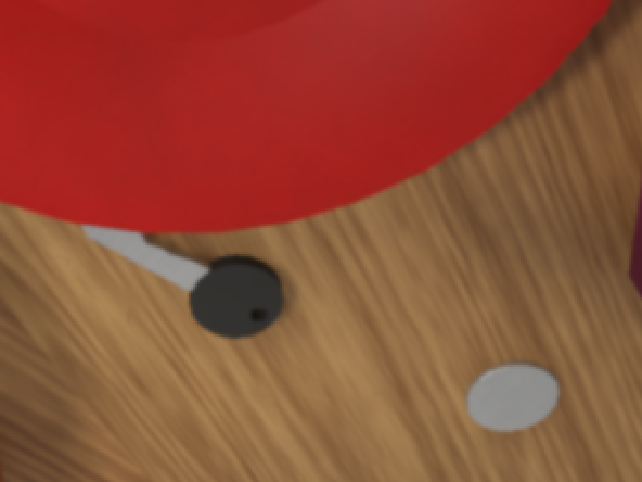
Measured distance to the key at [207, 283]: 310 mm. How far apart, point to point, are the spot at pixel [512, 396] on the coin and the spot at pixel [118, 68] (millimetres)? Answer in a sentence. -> I get 168 mm.
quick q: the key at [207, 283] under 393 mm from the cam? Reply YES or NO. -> YES.
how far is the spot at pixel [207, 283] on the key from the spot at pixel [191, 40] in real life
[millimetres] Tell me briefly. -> Straight line: 76 mm.
